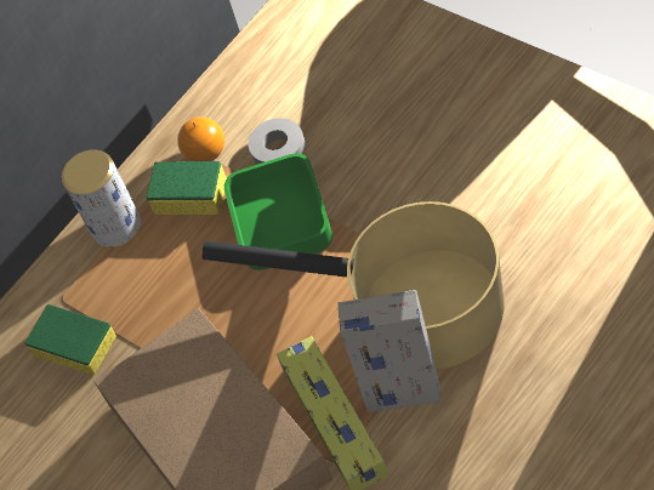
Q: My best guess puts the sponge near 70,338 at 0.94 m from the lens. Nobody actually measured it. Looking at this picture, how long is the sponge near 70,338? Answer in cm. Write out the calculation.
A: Depth: about 188.0 cm
Edge pixels: (34, 327), (107, 351)
Size in pixels = sqrt((107 - 34)^2 + (351 - 327)^2) = 77 px
Focal length: about 1560 px
Actual size = depth * size in pixels / focal length = 188.0 * 77 / 1560 = 9.3 cm
